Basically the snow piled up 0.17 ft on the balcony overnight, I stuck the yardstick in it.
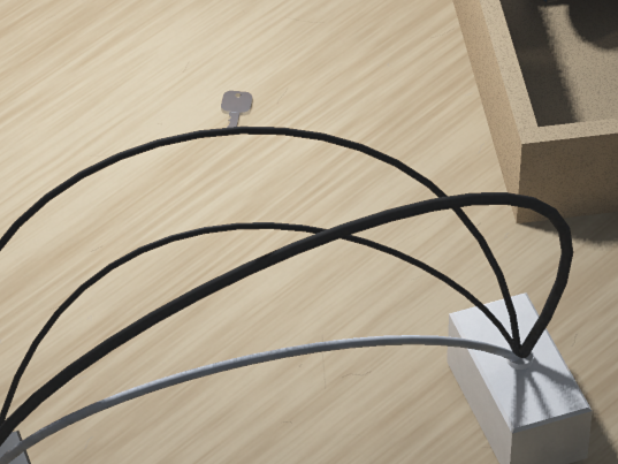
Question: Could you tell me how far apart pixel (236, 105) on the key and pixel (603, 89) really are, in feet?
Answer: 0.8 ft.

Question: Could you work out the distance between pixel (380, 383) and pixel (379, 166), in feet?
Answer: 0.6 ft.

